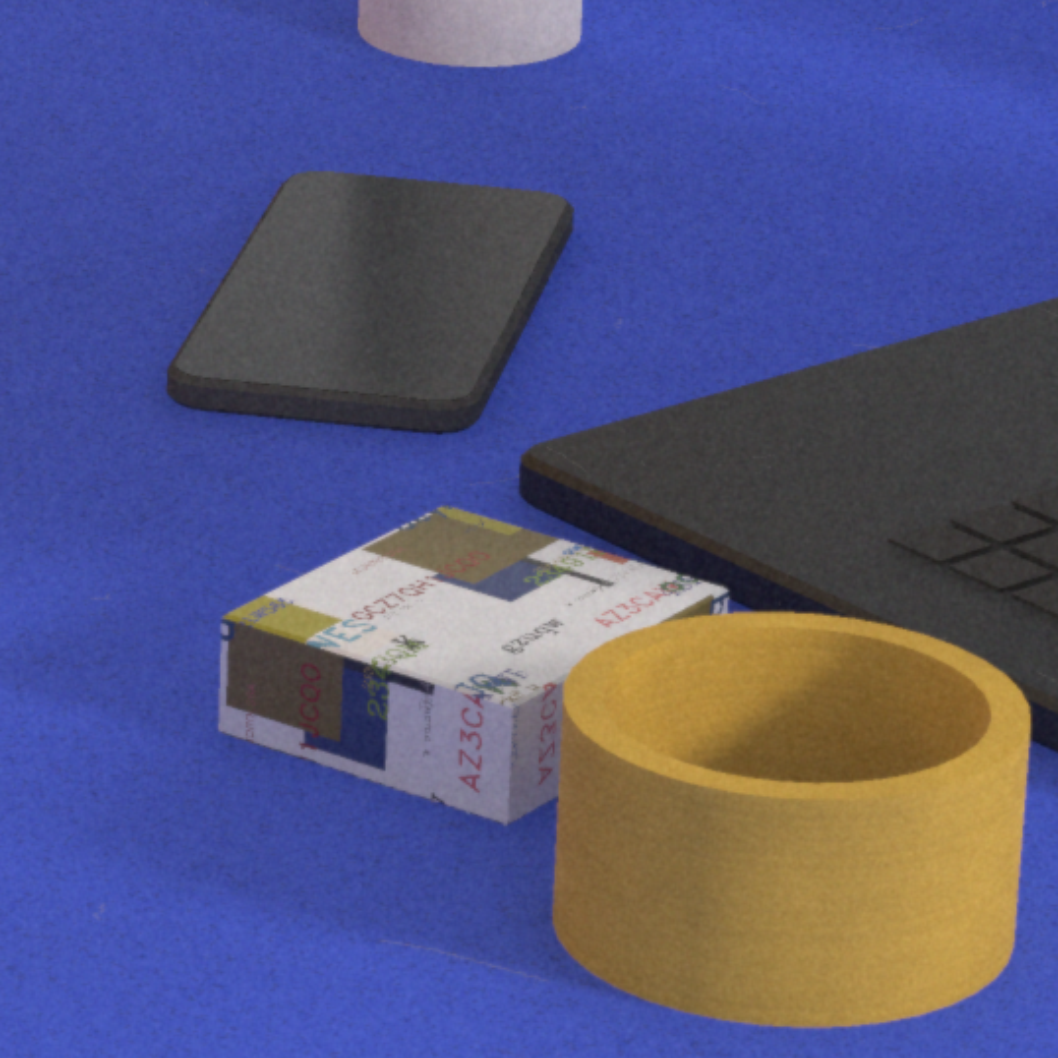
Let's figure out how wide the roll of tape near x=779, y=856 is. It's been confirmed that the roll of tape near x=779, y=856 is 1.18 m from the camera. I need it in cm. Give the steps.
Depth = 118.0 cm (your figure)
Edge pixels: (559, 807), (1020, 832)
Span in pixels = sqrt((1020 - 559)^2 + (832 - 807)^2) = 462 px
Focal length ≈ 7200 px
Real span = depth * span in pixels / focal length = 118.0 * 462 / 7200 = 7.6 cm
